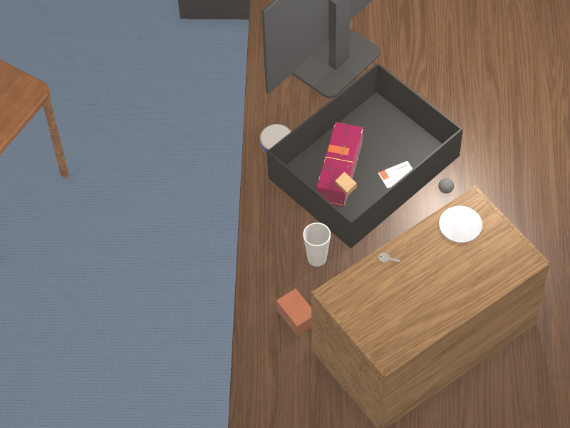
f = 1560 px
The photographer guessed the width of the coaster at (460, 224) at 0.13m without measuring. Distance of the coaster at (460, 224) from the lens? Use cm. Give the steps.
Actual span ≈ 9.8 cm
Endpoints: (439, 224), (482, 224)
Span in the image = 482 - 439 = 43 px
Distance from the camera = focal length * actual span / span in the image = 1560 * 9.8 / 43 = 355.5 cm
